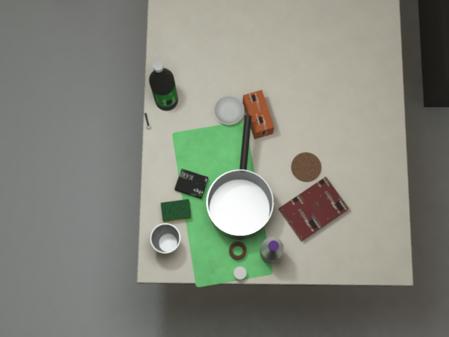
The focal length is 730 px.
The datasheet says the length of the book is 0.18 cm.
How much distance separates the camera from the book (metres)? 2.26 m
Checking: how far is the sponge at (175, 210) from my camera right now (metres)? 2.25 m
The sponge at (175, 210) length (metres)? 0.09 m
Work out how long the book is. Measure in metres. It looks closer to 0.18 m, so I'd double-check that 0.18 cm.
